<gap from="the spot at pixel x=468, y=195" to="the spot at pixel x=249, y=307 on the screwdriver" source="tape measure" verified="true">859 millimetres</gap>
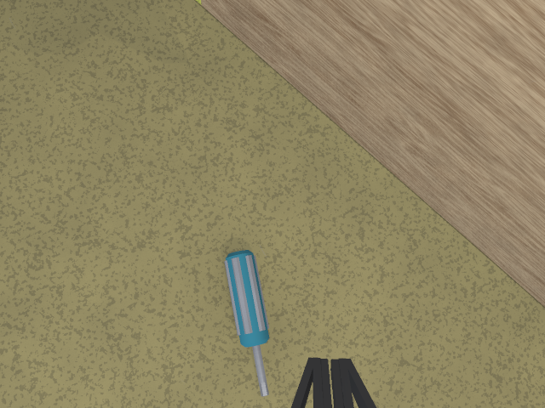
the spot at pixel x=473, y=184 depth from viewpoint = 1072 millimetres
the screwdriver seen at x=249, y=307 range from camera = 409 millimetres
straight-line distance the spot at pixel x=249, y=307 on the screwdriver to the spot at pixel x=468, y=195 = 859 millimetres
